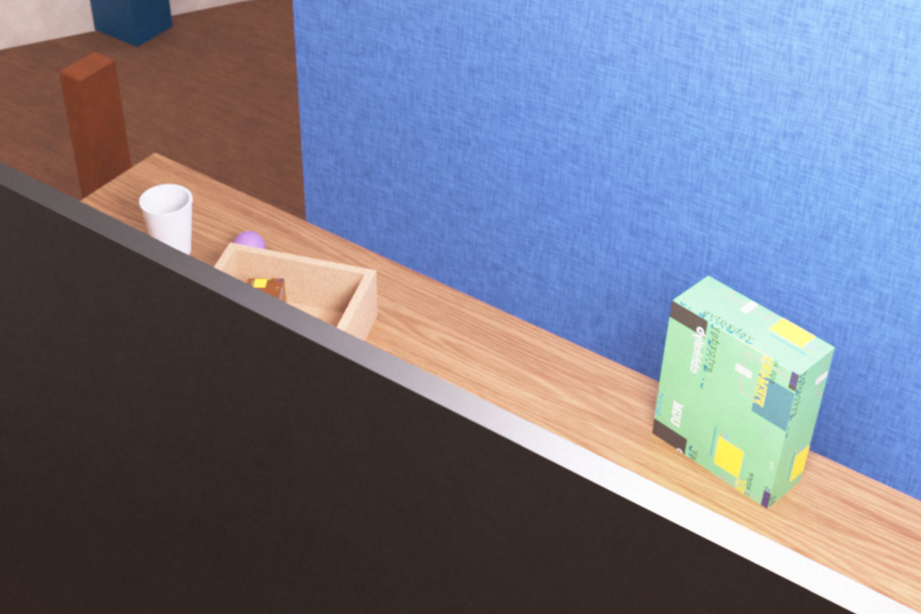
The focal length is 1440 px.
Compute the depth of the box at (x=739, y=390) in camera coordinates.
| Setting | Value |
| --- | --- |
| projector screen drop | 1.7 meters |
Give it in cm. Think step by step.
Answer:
Physical size ≈ 18.6 cm
Opposite edges: (664, 350), (812, 434)
Size in pixels = √((812 - 664)² + (434 - 350)²) = 170 px
Distance = focal length · physical size / size in pixels = 1440 · 18.6 / 170 = 157.6 cm
